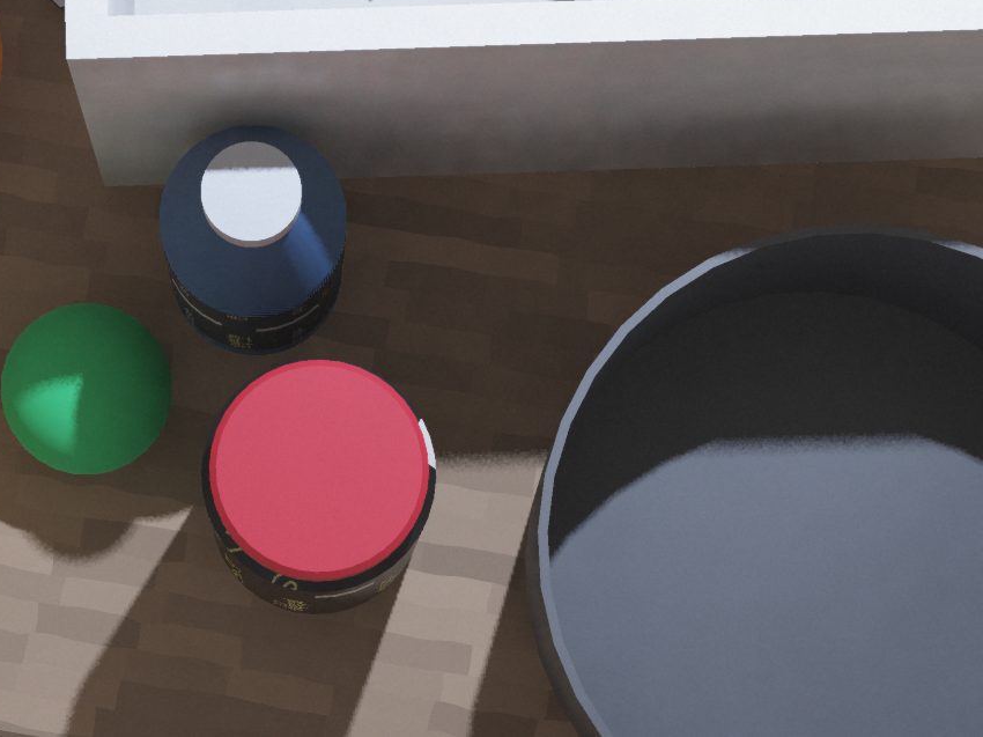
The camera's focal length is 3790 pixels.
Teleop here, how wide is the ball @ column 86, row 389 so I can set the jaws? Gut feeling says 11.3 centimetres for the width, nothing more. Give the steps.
Distance ≈ 124.4 cm
Endpoints: (1, 388), (171, 388)
Apparent size = 171 - 1 = 170 px
Real size = distance · apparent size / focal length = 124.4 · 170 / 3790 = 5.6 cm
